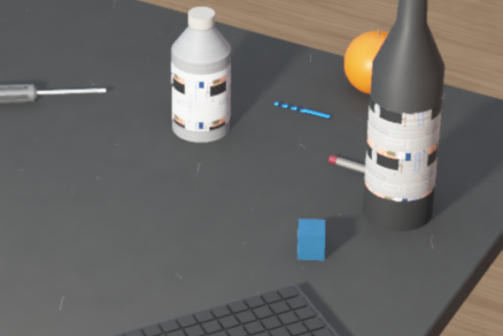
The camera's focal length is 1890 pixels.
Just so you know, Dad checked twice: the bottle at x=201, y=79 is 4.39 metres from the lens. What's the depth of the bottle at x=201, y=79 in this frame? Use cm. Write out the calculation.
Distance = 439.0 cm (given)
So the depth is 439.0 cm.
